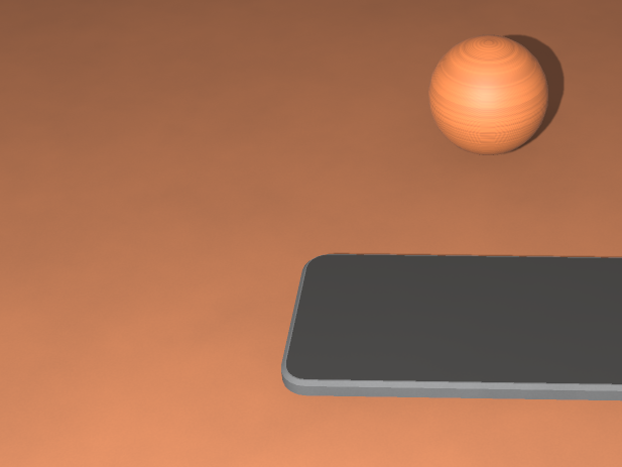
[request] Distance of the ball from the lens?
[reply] 49.6 centimeters.
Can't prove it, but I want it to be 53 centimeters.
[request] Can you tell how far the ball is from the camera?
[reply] 49.6 centimeters.
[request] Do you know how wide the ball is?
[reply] 5.5 centimeters.
